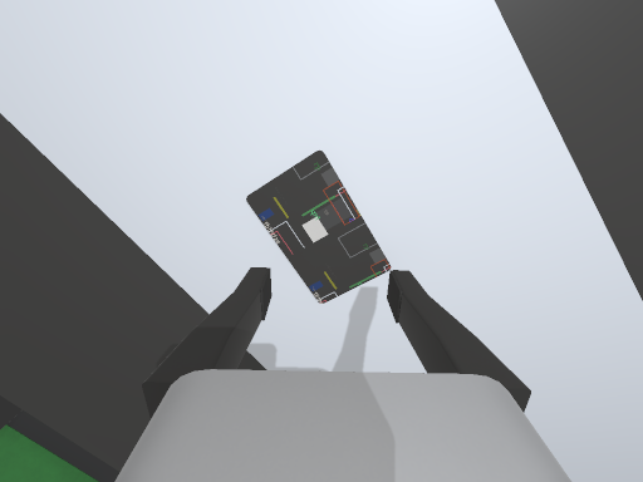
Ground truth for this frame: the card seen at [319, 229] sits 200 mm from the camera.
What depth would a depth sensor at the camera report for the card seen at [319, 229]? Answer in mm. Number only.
200
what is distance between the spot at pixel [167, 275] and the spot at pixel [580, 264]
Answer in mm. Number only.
291
